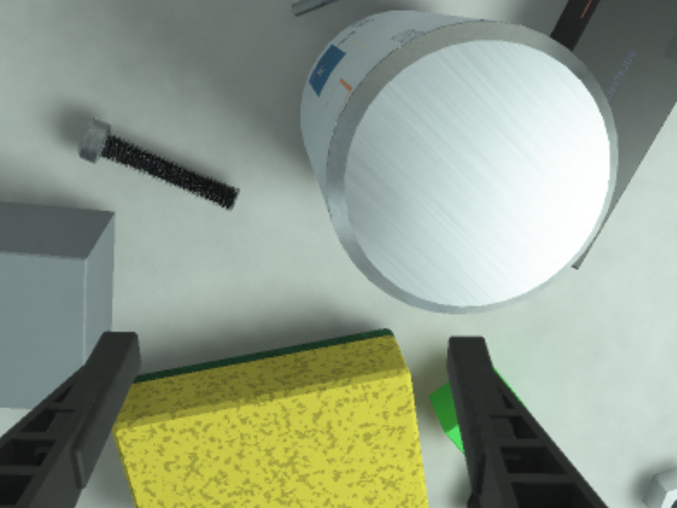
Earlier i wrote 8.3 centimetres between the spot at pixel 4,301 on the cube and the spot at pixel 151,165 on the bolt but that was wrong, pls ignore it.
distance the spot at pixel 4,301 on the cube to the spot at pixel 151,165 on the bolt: 7 centimetres.
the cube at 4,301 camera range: 24 centimetres.
